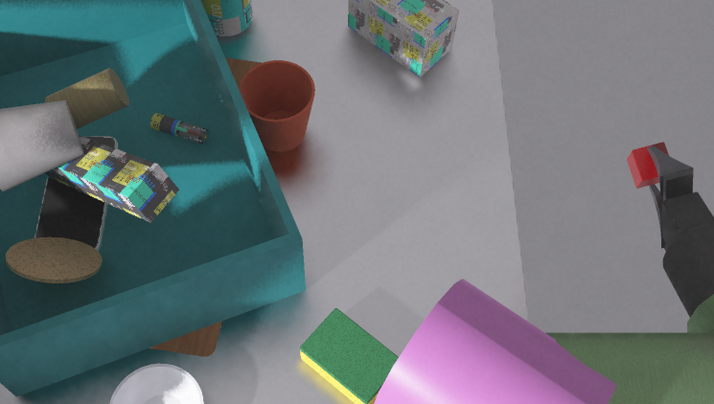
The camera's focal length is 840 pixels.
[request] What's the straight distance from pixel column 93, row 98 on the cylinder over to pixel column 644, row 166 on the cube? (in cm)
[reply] 54.3
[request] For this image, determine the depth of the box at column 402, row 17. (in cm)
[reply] 97.3
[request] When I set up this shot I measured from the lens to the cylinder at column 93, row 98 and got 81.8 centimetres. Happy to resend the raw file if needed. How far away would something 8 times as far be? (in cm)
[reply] 654.4
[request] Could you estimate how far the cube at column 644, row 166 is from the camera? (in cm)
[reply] 72.8
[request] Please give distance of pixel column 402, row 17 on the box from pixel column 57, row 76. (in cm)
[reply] 39.5
